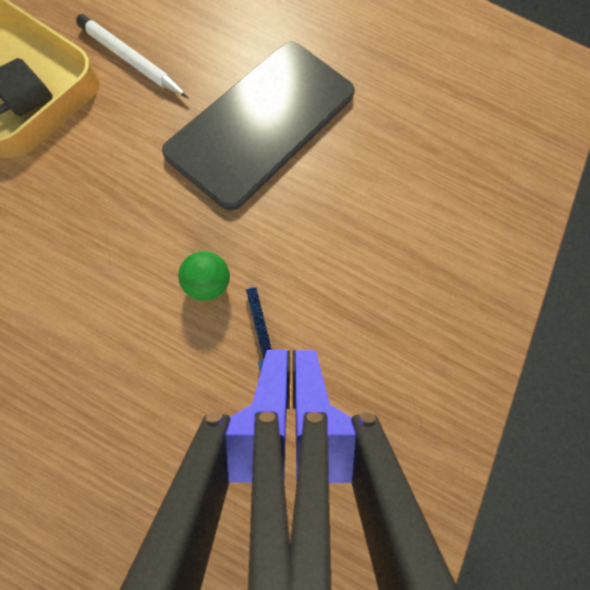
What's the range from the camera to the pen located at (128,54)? 26 cm.
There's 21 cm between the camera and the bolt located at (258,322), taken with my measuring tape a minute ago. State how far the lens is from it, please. 21 cm.
